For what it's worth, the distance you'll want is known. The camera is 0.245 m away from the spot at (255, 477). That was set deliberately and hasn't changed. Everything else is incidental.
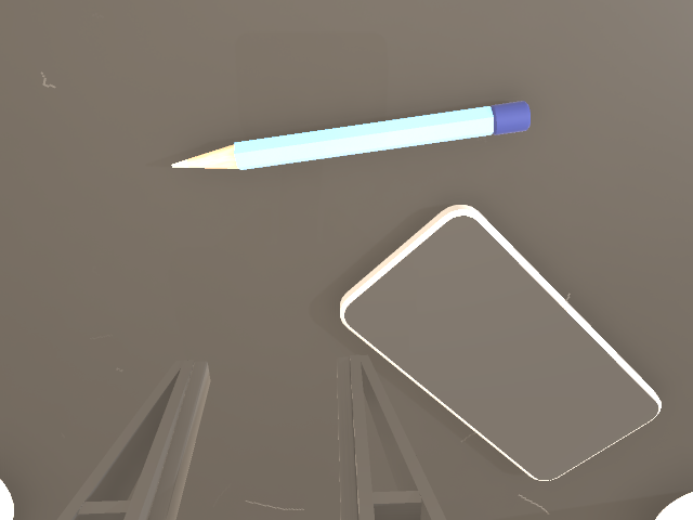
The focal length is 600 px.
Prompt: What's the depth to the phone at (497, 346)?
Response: 0.207 m.

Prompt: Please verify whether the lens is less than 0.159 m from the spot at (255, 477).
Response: No.

